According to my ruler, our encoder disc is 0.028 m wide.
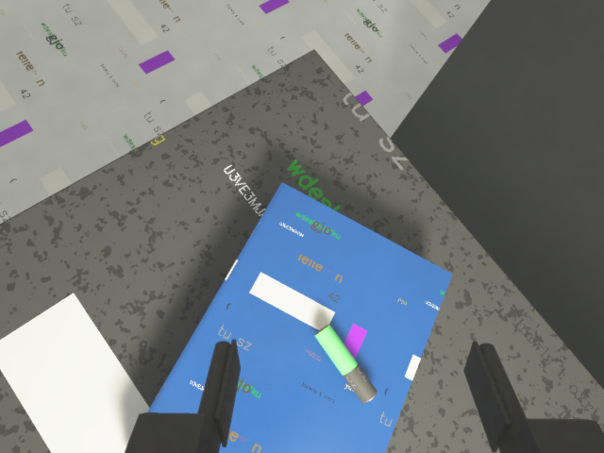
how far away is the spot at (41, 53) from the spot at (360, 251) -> 1.101 m
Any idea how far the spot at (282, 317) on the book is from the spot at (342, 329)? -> 0.035 m
